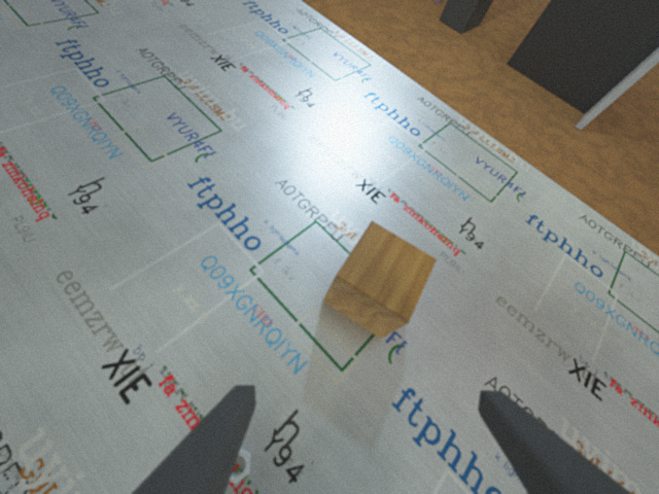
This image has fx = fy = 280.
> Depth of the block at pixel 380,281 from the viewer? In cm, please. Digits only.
12.2
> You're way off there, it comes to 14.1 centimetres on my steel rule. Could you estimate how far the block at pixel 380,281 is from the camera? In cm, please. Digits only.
14.1
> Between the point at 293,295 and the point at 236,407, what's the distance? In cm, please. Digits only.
8.7
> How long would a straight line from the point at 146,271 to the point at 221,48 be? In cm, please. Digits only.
23.8
